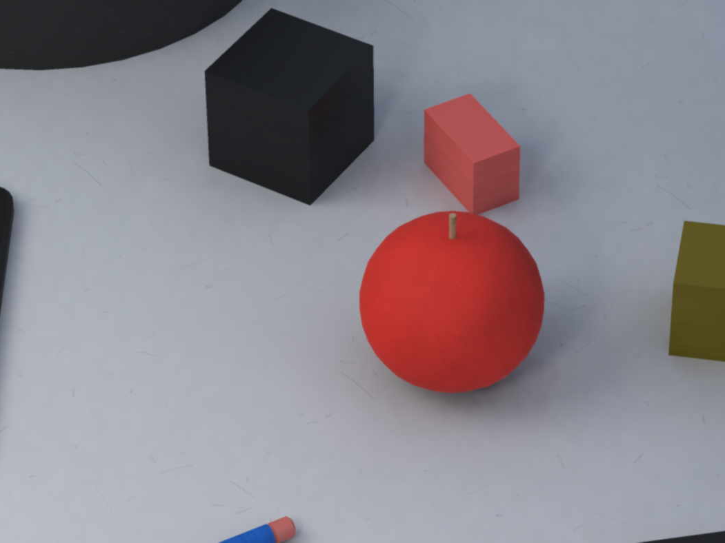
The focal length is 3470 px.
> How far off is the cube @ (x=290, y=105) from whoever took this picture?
1.31 metres
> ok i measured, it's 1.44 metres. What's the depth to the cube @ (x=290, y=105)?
1.44 metres
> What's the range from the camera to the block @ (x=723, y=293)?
1.37 metres
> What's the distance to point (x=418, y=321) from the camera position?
1.34 metres
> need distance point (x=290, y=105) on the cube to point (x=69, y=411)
0.16 metres
